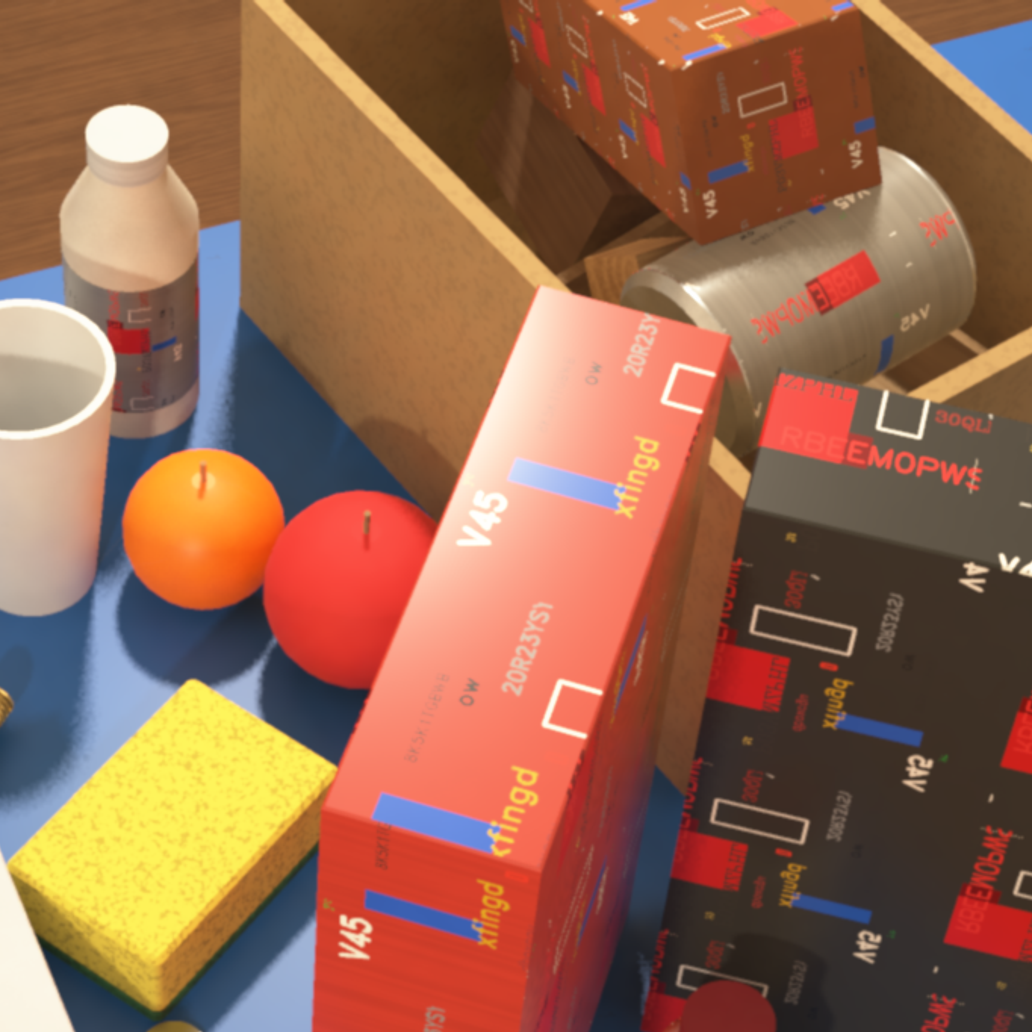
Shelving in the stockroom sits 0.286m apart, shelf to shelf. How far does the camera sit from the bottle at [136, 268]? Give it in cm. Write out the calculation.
Physical size ~ 5.1 cm
Endpoints: (62, 272), (198, 272)
Apparent size = 198 - 62 = 136 px
Focal length ~ 3240 px
Depth = focal length * physical size / apparent size = 3240 * 5.1 / 136 = 121.5 cm
